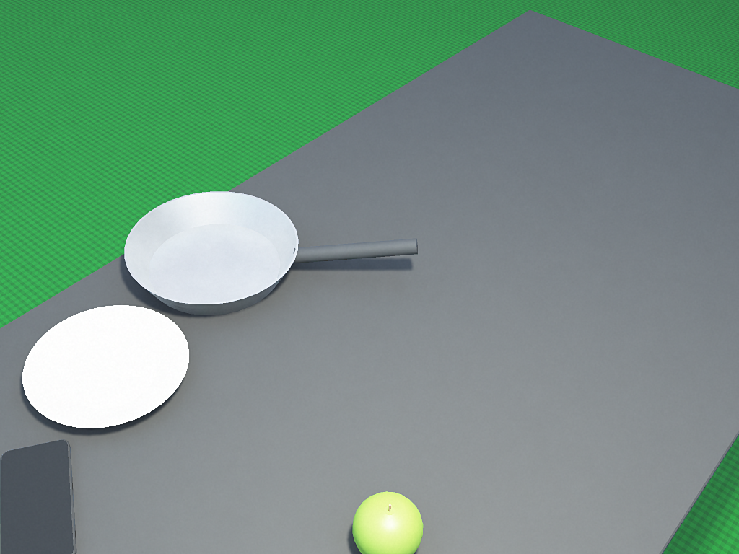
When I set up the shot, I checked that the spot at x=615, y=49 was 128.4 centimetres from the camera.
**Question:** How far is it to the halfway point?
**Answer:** 64.2 centimetres

